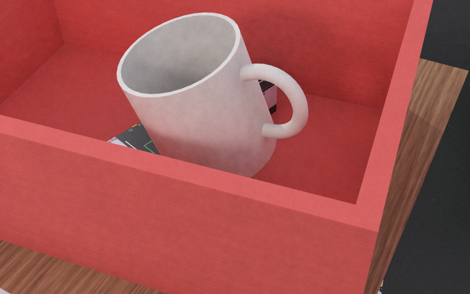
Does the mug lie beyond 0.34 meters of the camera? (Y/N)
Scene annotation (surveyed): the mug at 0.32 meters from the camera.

N

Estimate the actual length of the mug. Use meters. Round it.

0.11

